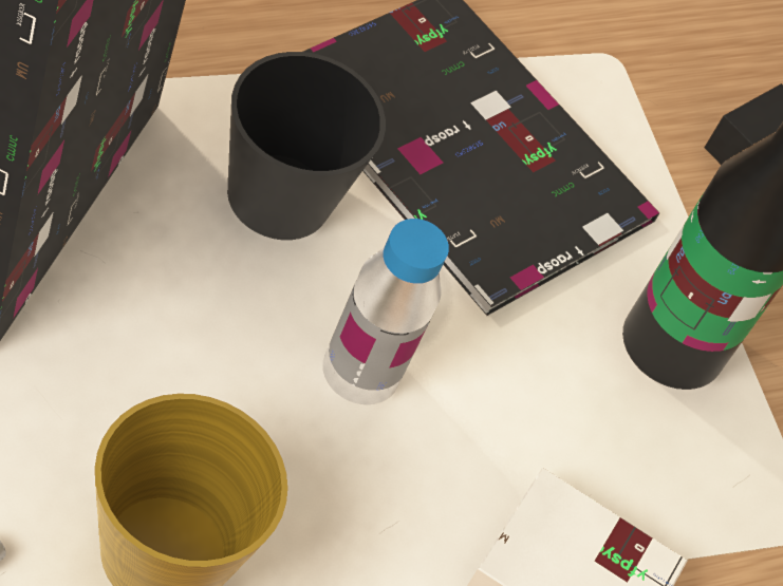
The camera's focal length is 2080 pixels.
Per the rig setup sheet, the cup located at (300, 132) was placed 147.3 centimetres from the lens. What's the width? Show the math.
Distance from the camera = 147.3 cm, as given
Edges: (229, 143), (377, 149)
Size in pixels = sqrt((377 - 229)^2 + (149 - 143)^2) = 148 px
True size = distance from the camera * size in pixels / focal length = 147.3 * 148 / 2080 = 10.5 cm
